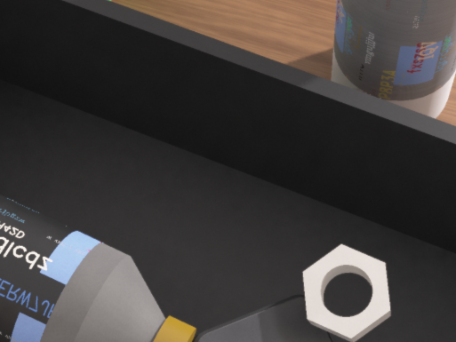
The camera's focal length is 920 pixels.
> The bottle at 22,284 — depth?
37.7 cm
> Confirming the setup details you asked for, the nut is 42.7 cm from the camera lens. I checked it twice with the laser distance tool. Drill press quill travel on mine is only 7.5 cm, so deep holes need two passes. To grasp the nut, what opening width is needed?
3.9 cm
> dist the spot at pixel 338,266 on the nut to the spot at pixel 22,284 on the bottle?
14.1 cm
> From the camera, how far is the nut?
42.7 cm
